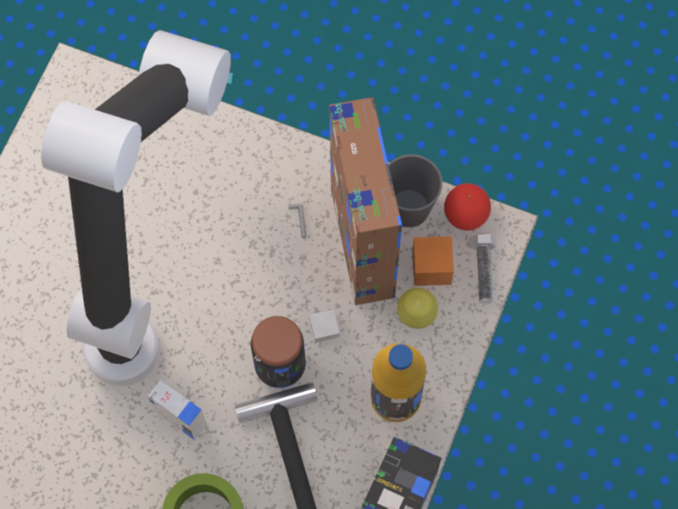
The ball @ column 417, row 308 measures 6 centimeters across.
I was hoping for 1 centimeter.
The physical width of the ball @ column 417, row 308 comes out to 6 centimeters.
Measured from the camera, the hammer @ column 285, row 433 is 204 centimeters away.
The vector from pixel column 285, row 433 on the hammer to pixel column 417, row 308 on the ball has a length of 25 centimeters.
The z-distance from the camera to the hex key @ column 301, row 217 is 217 centimeters.
